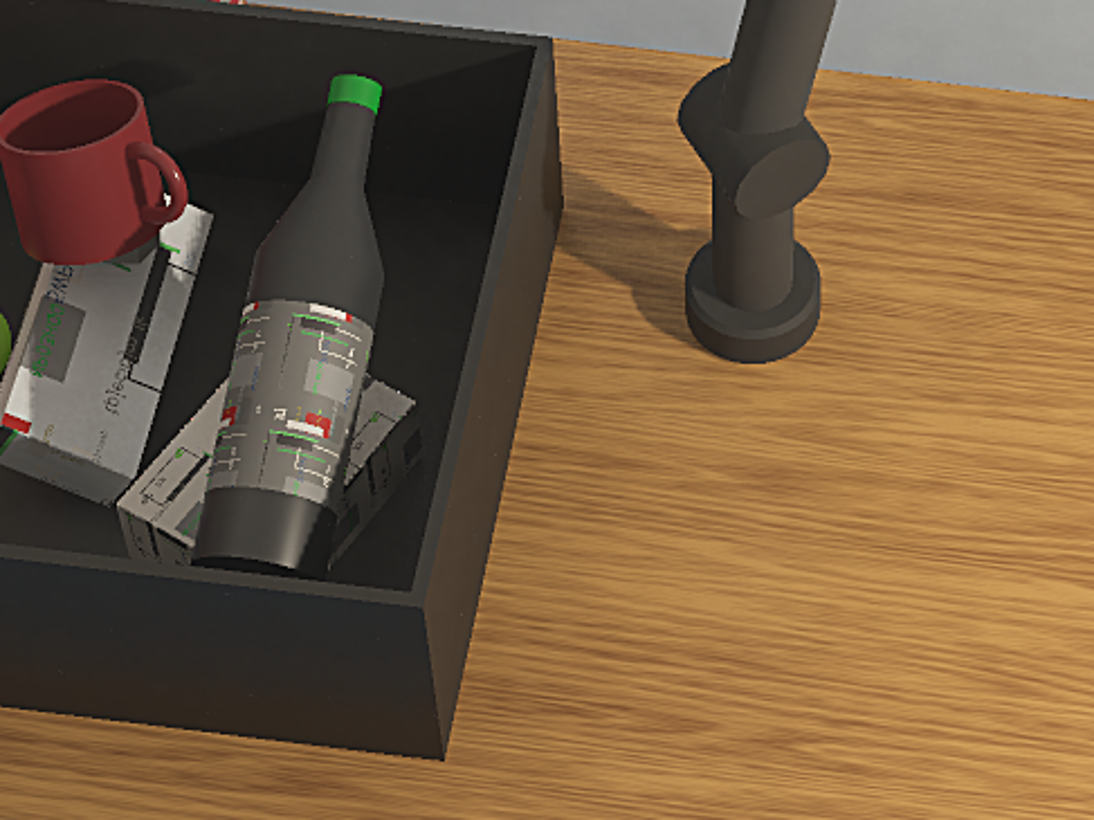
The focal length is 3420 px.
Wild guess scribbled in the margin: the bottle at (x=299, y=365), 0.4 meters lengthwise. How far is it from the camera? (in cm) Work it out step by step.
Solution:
Real size ~ 30.7 cm
Edges: (257, 574), (361, 77)
Apparent size = sqrt((361 - 257)**2 + (574 - 77)**2) = 508 px
Depth = focal length * real size / apparent size = 3420 * 30.7 / 508 = 206.7 cm
